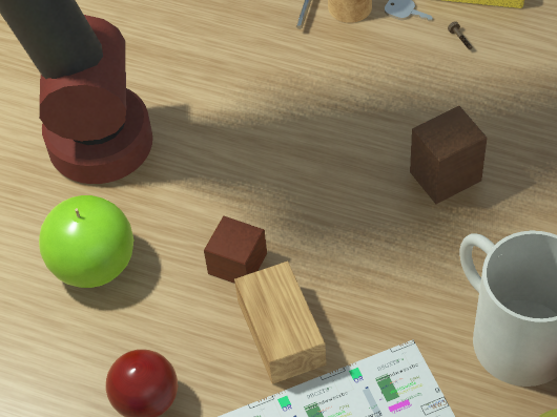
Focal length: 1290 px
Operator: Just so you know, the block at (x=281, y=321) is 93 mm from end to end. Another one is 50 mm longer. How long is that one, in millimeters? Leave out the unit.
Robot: 143
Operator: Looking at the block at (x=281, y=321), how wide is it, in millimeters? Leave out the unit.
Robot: 52
